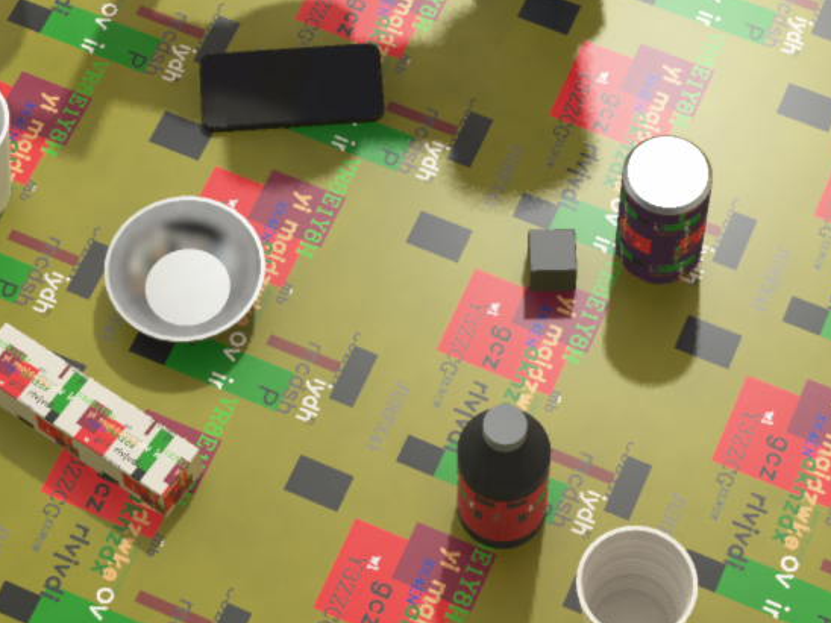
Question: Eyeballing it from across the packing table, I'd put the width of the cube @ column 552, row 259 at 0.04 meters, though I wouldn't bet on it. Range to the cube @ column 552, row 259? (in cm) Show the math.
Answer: True size ≈ 3.5 cm
Endpoints: (528, 259), (575, 259)
Apparent size = 575 − 528 = 47 px
Focal length ≈ 3090 px
Depth = focal length × true size ÷ apparent size = 3090 × 3.5 ÷ 47 = 230.1 cm
